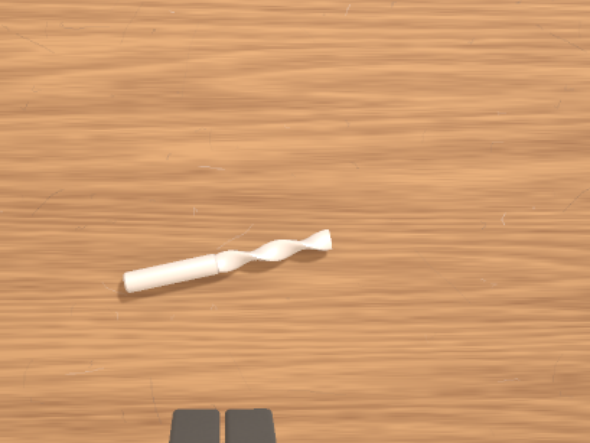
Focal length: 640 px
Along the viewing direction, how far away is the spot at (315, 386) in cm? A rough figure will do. 19 cm
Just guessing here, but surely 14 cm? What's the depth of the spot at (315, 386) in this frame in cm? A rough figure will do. 19 cm
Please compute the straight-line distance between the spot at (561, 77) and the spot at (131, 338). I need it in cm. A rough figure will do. 15 cm
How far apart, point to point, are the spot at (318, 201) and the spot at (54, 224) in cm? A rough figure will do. 8 cm
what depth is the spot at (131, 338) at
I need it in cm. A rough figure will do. 19 cm
